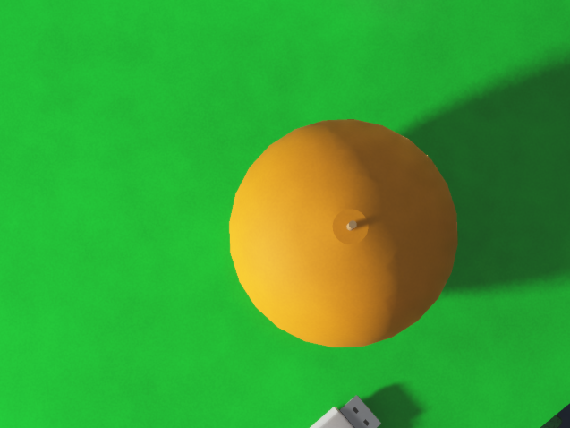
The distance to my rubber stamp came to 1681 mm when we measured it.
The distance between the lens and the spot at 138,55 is 460 mm.
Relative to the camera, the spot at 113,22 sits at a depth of 461 mm.
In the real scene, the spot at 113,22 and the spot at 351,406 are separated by 172 mm, point to point.
